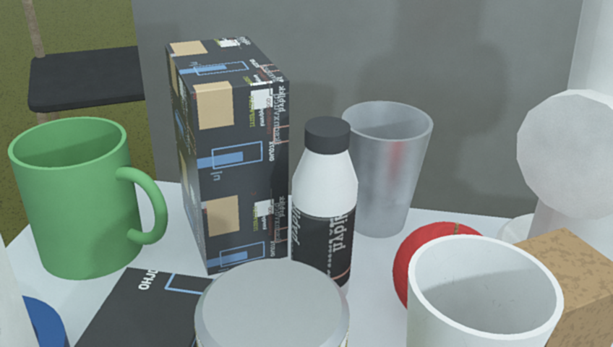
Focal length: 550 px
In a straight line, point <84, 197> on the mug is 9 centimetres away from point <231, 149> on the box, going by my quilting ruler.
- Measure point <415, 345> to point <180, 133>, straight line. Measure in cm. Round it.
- 20 centimetres
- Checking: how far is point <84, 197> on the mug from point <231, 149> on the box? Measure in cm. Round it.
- 9 centimetres
